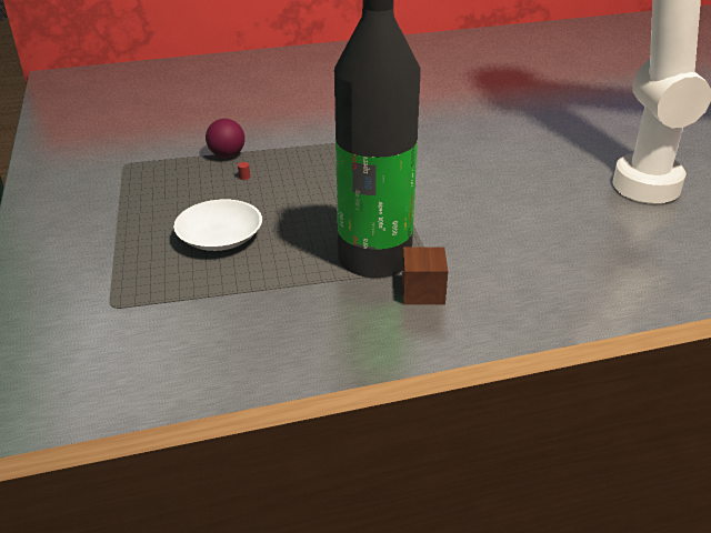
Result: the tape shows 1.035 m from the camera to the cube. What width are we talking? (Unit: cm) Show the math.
Depth ≈ 103.5 cm, as given
Edge pixels: (402, 275), (447, 275)
Apparent span = 447 − 402 = 45 px
Focal length ≈ 750 px
Real span = depth × apparent span / focal length = 103.5 × 45 / 750 = 6.2 cm
